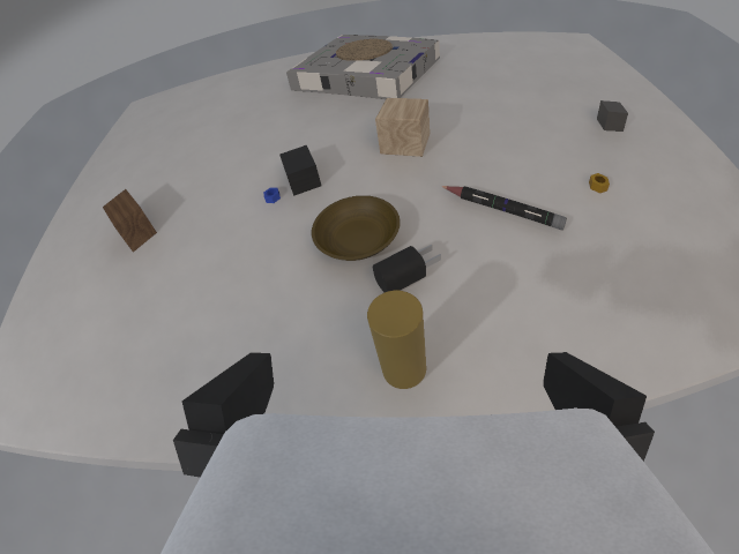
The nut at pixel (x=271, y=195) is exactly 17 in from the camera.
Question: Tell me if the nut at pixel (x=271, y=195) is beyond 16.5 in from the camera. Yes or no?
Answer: Yes.

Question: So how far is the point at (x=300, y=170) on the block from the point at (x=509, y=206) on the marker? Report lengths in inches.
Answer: I get 8.5 in.

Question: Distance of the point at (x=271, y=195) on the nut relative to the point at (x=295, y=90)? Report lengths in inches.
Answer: It comes to 11 in.

